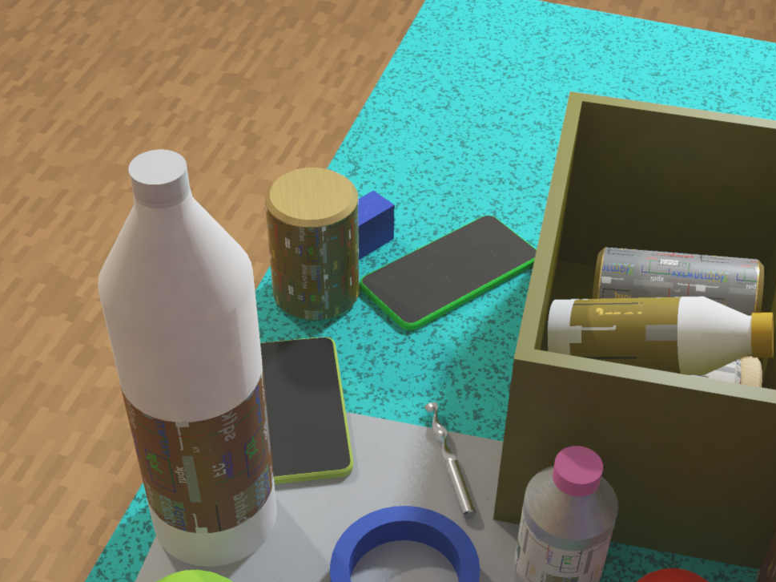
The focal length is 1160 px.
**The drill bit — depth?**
approx. 86.1 centimeters

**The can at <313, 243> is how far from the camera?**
approx. 91.1 centimeters

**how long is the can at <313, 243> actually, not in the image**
approx. 12.5 centimeters

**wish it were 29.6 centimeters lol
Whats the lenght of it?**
approx. 12.5 centimeters

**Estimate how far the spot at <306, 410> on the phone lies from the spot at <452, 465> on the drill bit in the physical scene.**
approx. 12.4 centimeters

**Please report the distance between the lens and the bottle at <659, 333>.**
approx. 76.5 centimeters

